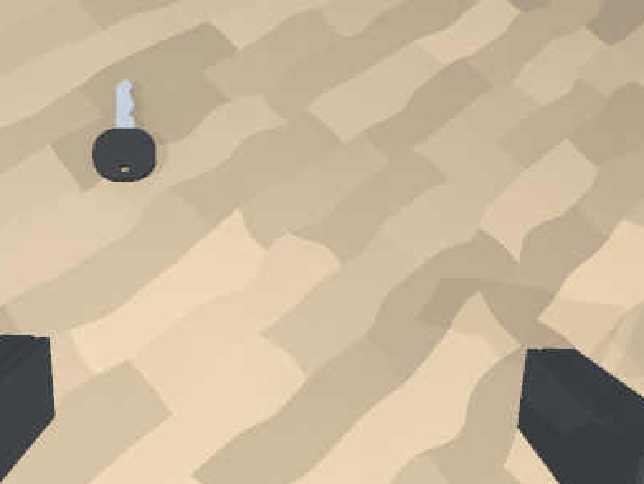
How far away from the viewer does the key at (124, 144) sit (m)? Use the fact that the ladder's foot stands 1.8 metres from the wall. Roughly 0.211 metres
